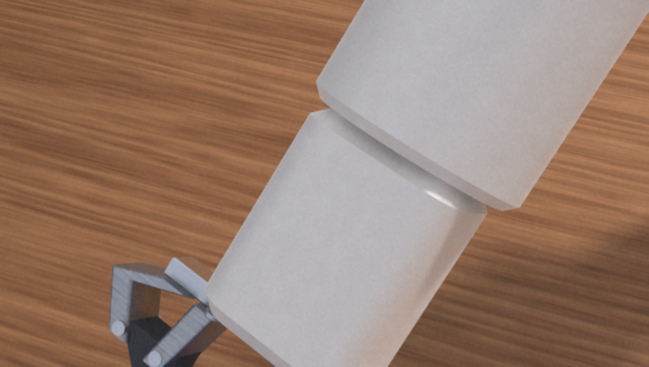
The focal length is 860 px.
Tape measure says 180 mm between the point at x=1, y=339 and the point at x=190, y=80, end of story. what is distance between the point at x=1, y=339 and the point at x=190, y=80 180 mm.
